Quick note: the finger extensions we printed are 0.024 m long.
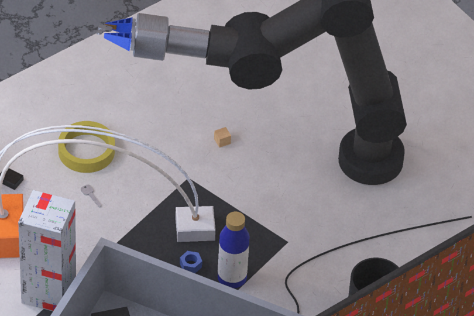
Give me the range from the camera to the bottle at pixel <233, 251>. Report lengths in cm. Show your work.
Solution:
Physical size: about 4.7 cm
Edges: (218, 249), (248, 250)
Size in pixels = sqrt((248 - 218)^2 + (250 - 249)^2) = 30 px
Focal length: about 2640 px
Depth = focal length * physical size / size in pixels = 2640 * 4.7 / 30 = 413.6 cm
